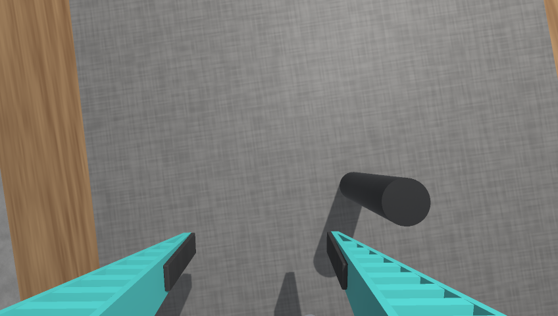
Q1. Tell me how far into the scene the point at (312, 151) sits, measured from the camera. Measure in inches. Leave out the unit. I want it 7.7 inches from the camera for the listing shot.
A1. 7.9

